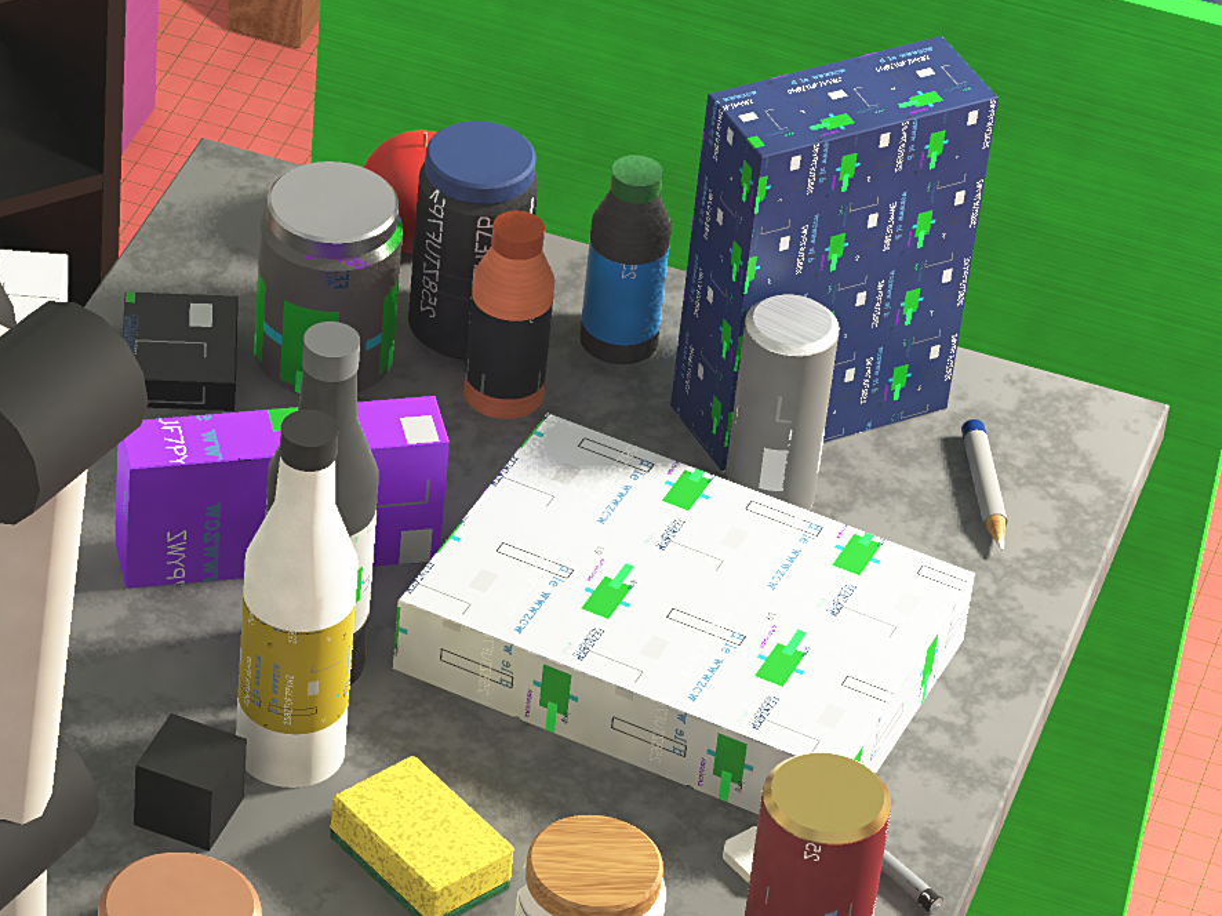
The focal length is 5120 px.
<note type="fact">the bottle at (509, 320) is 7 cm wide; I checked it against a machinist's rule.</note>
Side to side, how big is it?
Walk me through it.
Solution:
Actual size = 7.0 cm (as stated)
No estimate is needed, so the answer is 7.0 cm.
